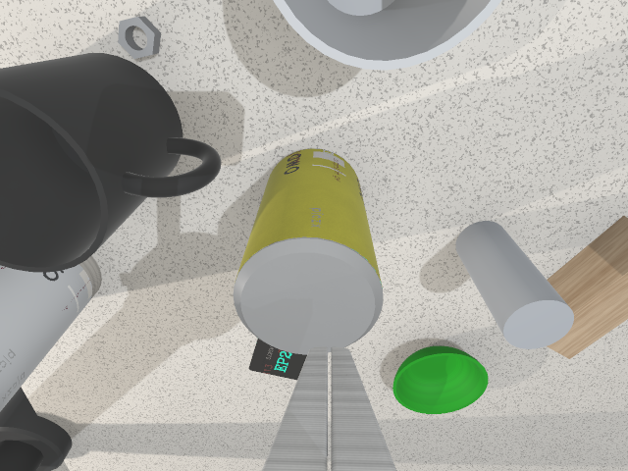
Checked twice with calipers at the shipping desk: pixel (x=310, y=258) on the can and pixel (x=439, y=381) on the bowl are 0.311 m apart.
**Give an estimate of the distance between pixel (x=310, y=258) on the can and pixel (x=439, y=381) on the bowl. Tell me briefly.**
It comes to 0.311 m.

